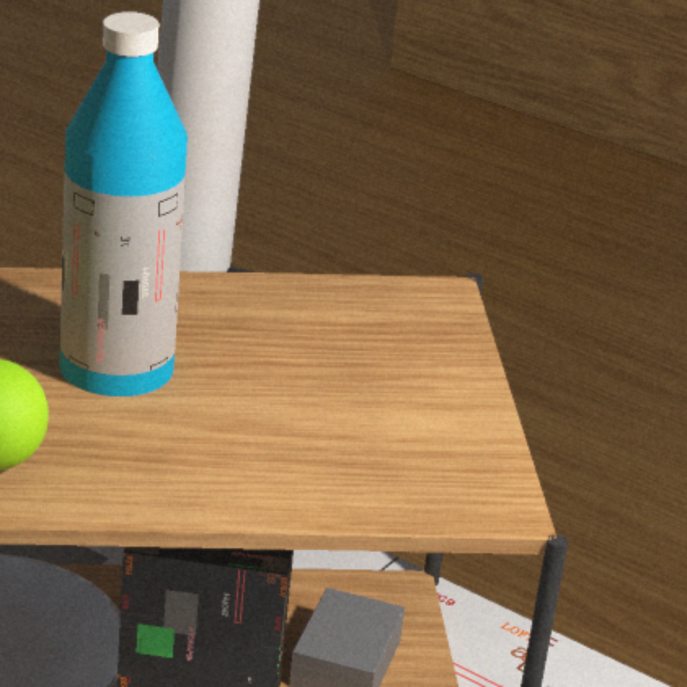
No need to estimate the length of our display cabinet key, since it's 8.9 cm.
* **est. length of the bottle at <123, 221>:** 22 cm
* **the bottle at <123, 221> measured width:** 7 cm
